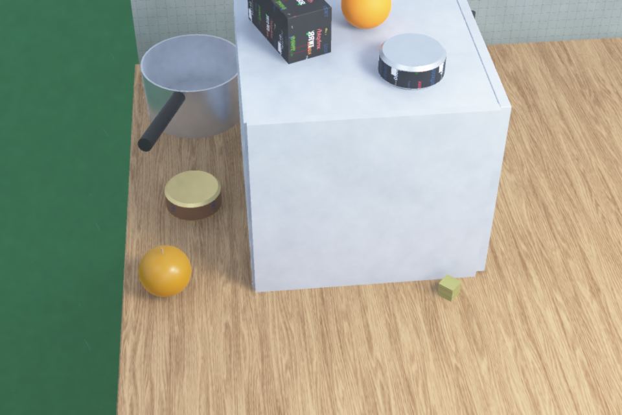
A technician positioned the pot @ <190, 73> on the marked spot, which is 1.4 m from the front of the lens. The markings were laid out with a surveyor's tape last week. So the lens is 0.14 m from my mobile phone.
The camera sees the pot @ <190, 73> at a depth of 1.4 m.
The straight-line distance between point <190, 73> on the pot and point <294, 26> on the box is 0.42 m.
